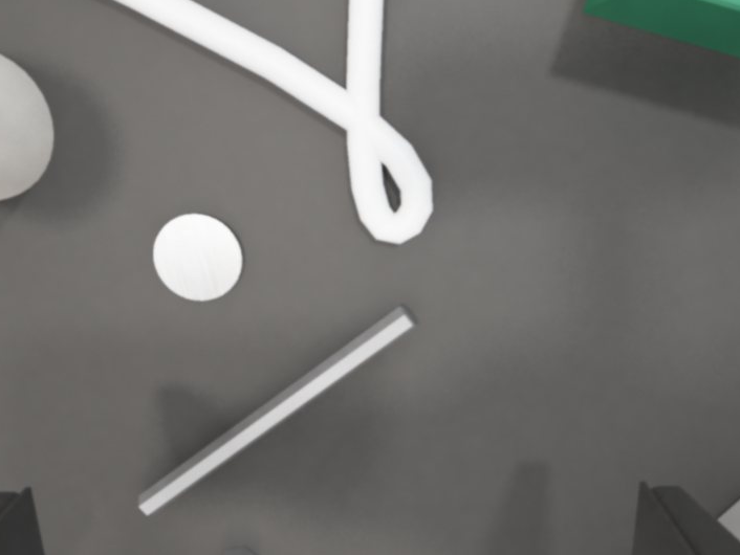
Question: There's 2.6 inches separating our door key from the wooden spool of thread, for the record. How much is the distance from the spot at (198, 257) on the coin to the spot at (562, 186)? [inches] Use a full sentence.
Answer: The segment joining the spot at (198, 257) on the coin and the spot at (562, 186) has a length of 3.3 inches.

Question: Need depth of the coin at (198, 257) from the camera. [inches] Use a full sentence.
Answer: The coin at (198, 257) sits 5.6 inches from the camera.

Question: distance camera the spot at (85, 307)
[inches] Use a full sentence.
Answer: The spot at (85, 307) is at a depth of 5.9 inches.

